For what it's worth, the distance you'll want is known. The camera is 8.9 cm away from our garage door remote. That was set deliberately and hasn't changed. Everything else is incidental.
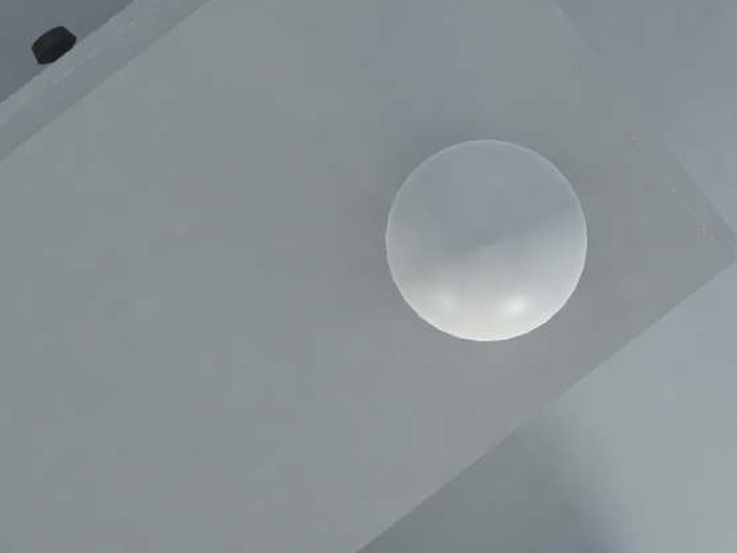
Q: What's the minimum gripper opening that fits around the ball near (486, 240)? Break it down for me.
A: Distance from the camera ~ 33.0 cm
Edges: (386, 240), (586, 240)
Span in the image = 586 - 386 = 200 px
Focal length ~ 1210 px
True span = distance from the camera * span in the image / focal length = 33.0 * 200 / 1210 = 5.5 cm
